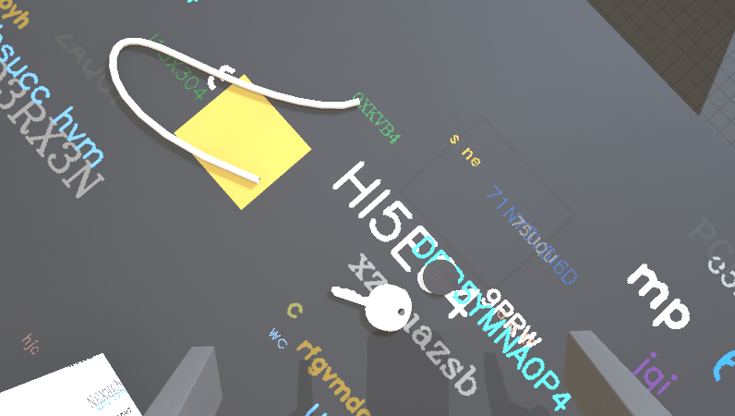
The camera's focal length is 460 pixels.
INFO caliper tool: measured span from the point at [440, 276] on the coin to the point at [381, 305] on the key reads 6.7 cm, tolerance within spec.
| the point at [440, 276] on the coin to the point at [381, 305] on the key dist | 6.7 cm. |
